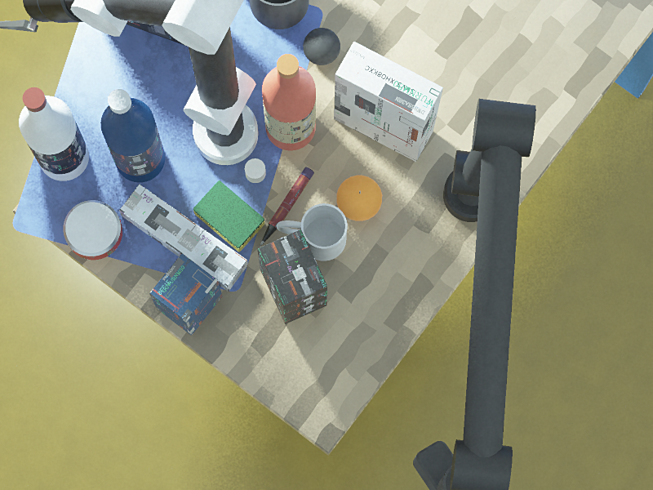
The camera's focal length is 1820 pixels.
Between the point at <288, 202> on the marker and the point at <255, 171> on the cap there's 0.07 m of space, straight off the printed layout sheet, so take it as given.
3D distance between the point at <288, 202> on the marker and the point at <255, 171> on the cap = 0.07 m
